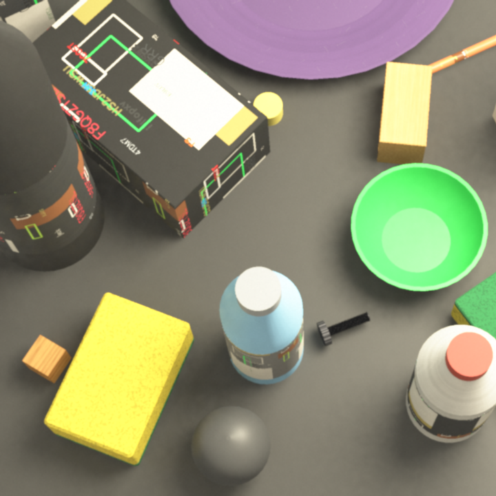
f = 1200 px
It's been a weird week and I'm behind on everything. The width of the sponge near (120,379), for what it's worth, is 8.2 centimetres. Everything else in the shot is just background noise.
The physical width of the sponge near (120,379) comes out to 8.2 centimetres.
